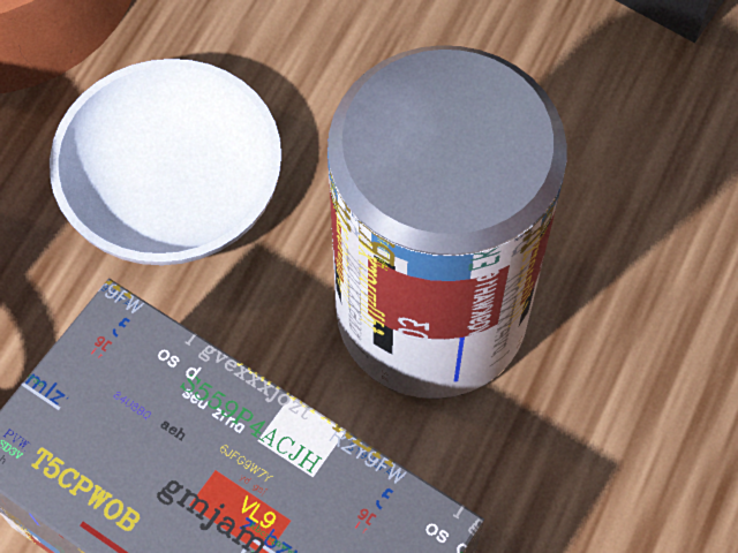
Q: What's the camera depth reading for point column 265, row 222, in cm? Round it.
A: 53
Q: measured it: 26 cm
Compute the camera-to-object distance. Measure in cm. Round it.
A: 26
